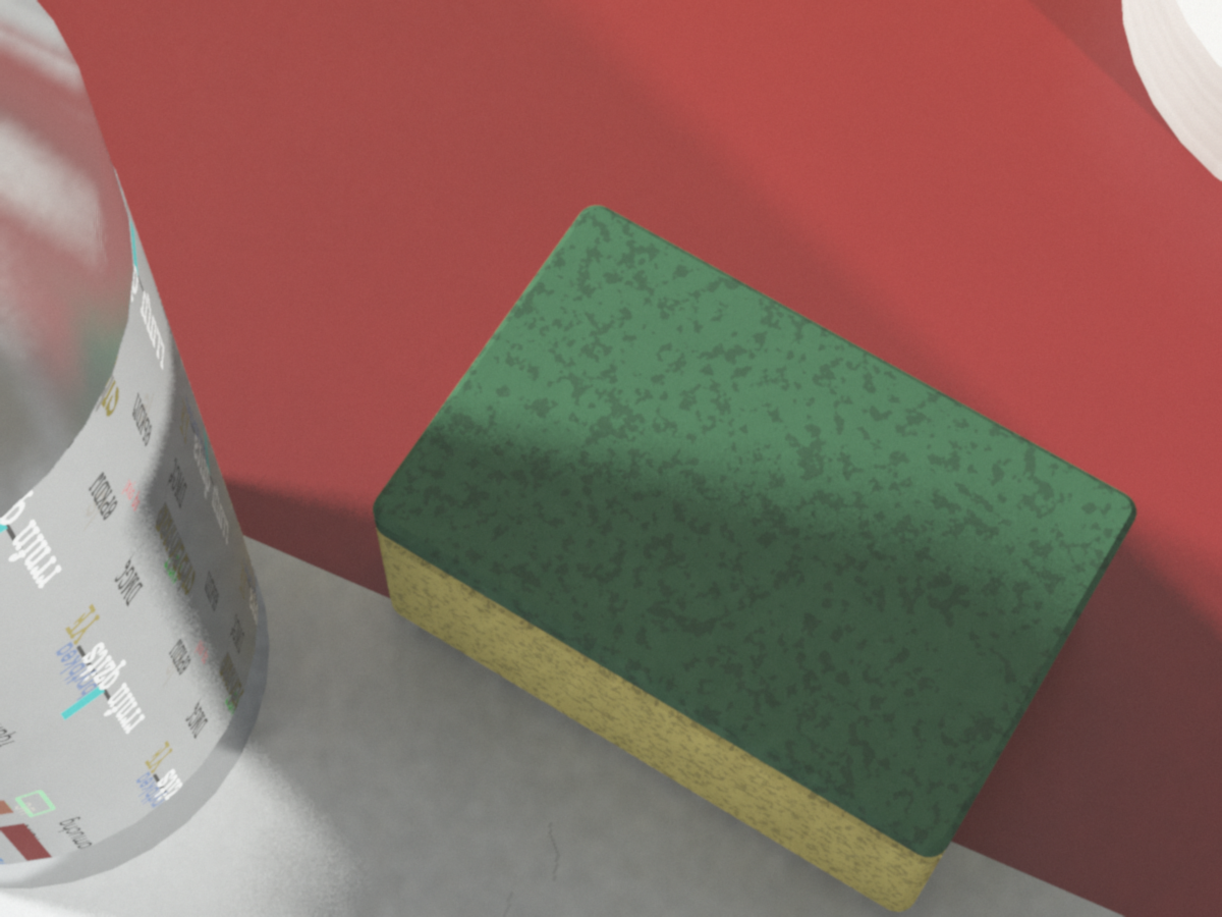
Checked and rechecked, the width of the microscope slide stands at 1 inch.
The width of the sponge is 3.5 inches.
